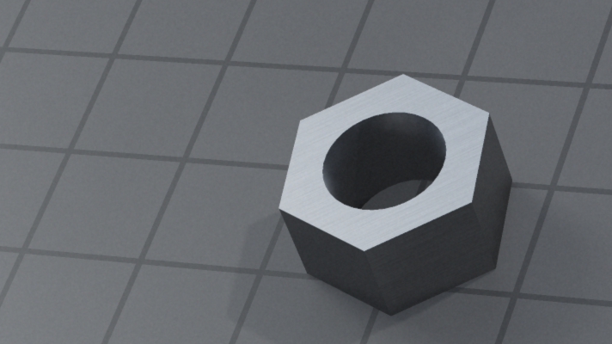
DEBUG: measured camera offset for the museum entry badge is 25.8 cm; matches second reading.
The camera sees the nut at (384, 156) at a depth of 62.7 cm.
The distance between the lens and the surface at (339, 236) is 60.1 cm.
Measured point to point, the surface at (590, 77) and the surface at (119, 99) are 10.2 cm apart.
